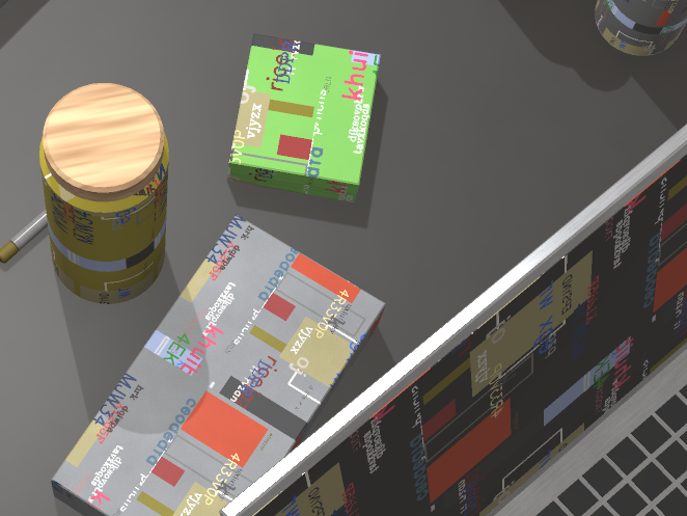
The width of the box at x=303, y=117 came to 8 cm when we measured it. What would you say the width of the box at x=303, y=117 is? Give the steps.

True size ≈ 8.0 cm (as stated)
So the width is 8.0 cm.
